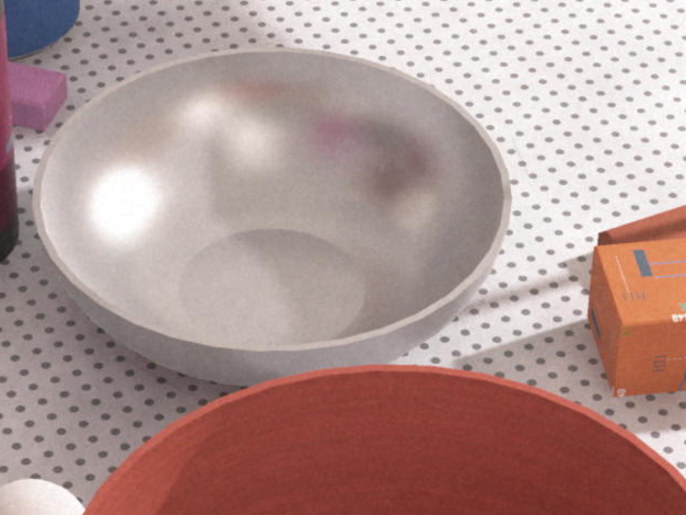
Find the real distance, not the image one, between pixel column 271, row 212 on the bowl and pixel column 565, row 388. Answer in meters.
0.144
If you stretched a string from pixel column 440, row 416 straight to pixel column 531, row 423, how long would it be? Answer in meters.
0.03
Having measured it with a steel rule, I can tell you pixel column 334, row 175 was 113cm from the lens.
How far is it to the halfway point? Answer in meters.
0.565
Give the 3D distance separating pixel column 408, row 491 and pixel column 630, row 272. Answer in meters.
0.164
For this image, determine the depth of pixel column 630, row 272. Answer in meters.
1.056
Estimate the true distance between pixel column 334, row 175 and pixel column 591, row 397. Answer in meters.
0.143
